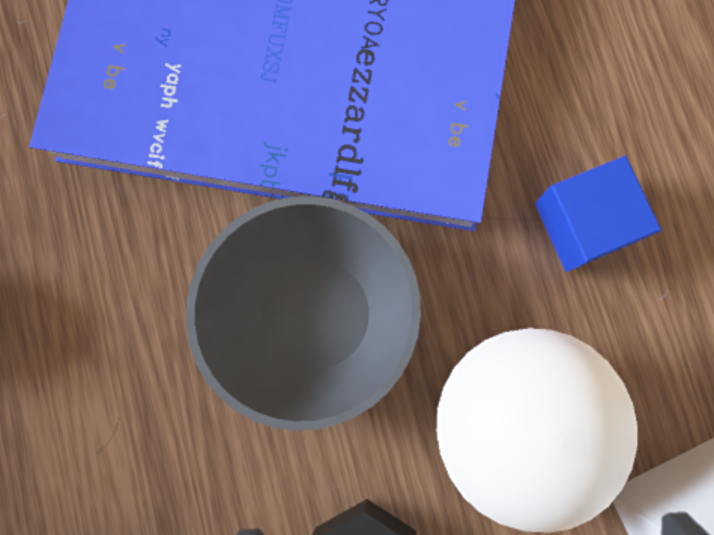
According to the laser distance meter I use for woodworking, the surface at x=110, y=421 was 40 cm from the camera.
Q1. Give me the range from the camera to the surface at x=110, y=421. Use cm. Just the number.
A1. 40

